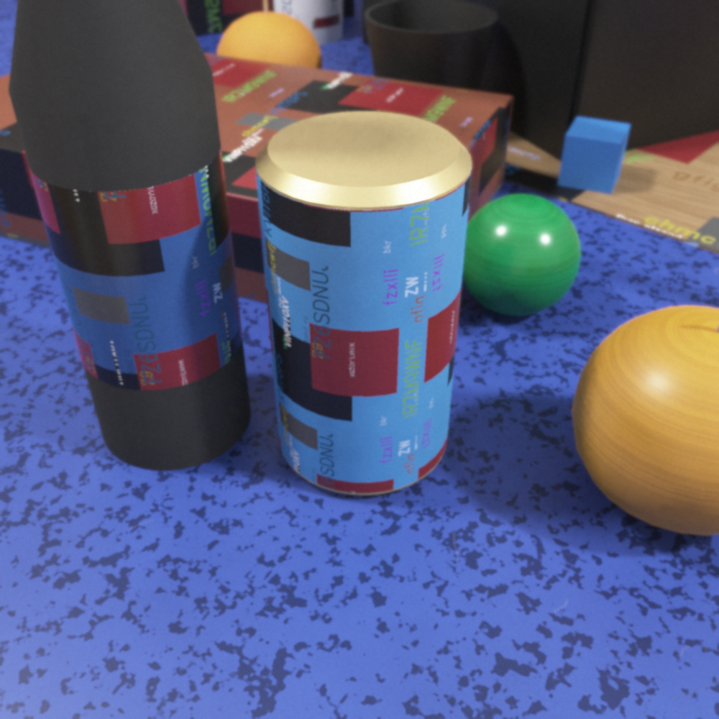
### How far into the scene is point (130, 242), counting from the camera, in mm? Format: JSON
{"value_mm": 240}

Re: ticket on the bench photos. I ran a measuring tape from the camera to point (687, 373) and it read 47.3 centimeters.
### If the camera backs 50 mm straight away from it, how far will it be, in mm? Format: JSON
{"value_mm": 523}

